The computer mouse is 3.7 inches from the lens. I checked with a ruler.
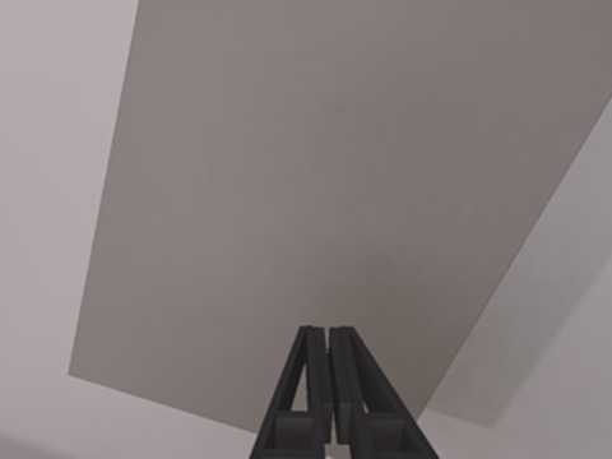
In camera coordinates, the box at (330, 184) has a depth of 7.1 inches.
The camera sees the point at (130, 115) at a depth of 6.8 inches.
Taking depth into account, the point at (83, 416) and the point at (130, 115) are 8.9 inches apart.
